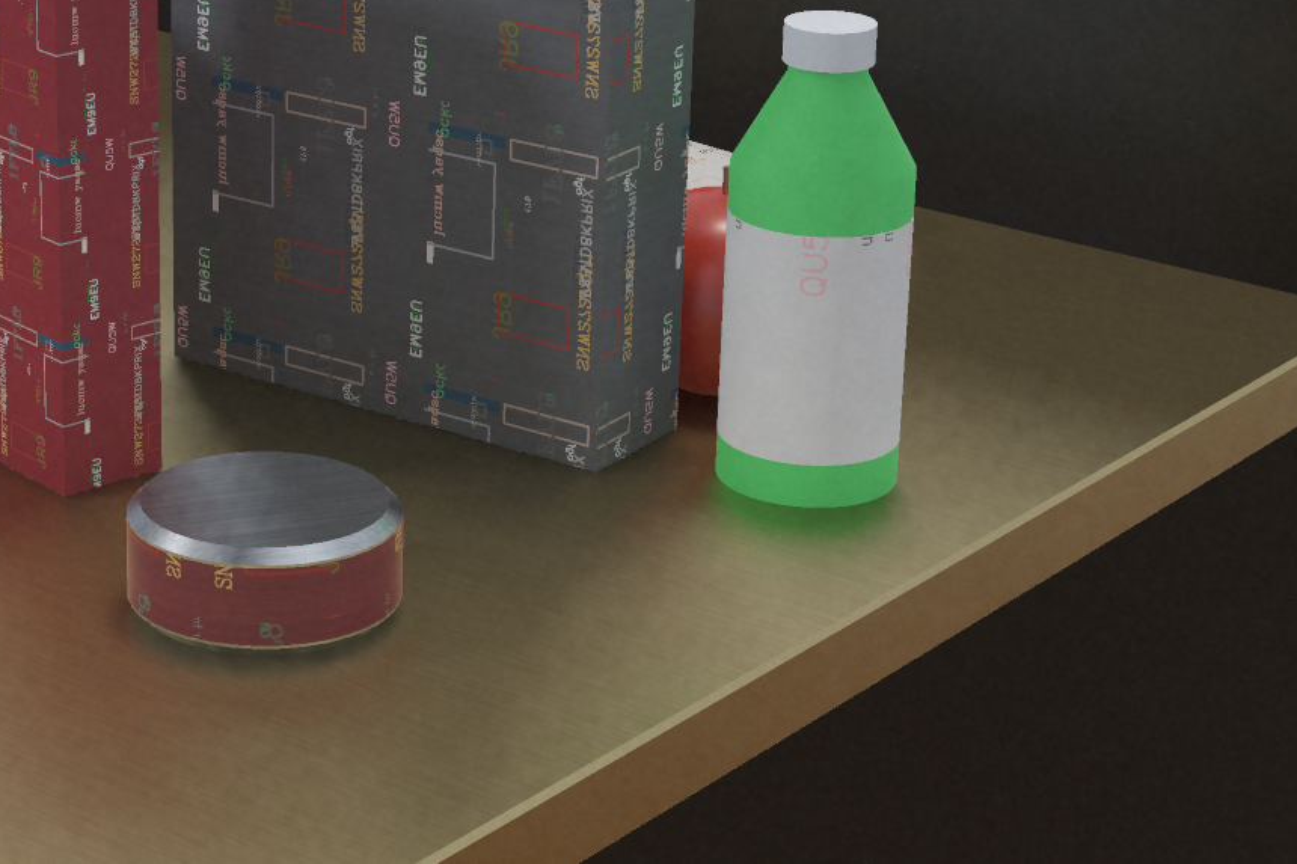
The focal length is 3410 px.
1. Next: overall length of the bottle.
approximately 16 centimetres
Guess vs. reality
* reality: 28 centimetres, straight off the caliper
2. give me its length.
28 centimetres
